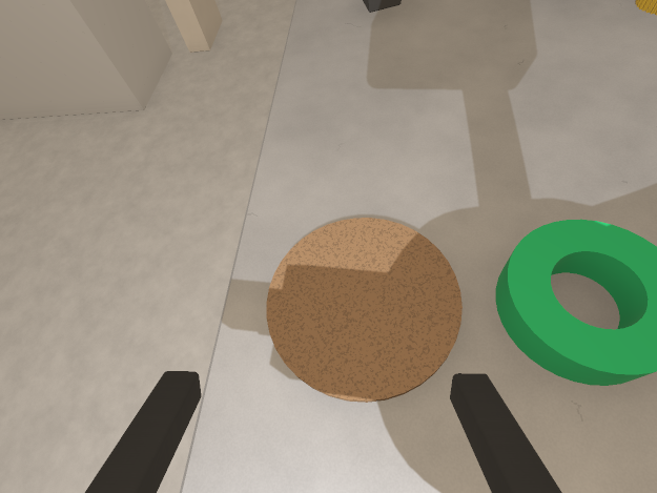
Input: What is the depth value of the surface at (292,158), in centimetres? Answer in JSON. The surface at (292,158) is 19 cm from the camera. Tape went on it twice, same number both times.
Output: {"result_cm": 19}
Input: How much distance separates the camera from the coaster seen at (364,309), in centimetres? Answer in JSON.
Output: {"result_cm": 13.9}
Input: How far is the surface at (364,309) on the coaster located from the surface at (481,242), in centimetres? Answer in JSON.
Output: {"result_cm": 5.7}
